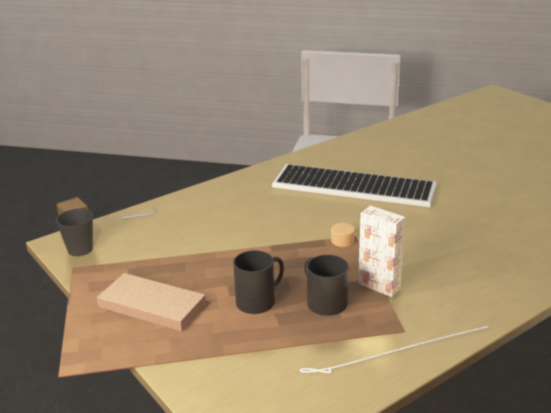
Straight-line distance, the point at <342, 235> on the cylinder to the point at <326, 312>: 0.27 metres.
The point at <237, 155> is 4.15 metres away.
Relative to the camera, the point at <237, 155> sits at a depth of 4.15 metres.
